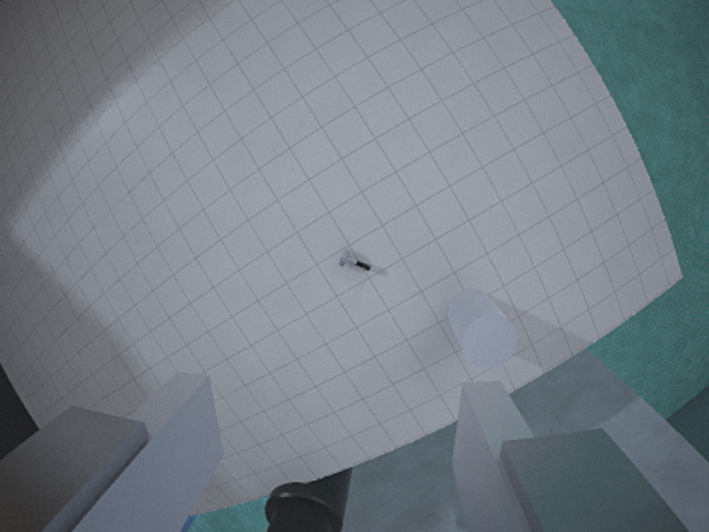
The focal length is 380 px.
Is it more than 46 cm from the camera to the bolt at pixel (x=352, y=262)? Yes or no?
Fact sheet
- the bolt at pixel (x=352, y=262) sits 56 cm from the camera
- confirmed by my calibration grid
yes
